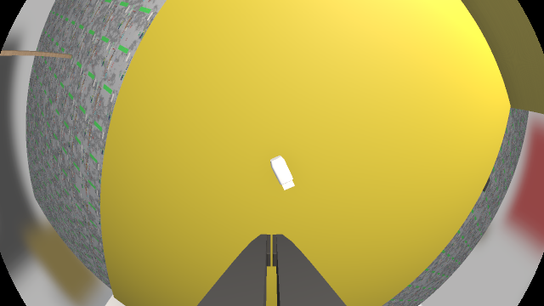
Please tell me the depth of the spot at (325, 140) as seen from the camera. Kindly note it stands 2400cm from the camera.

Roughly 20.1cm. The 2400cm figure must have the wrong number or unit.

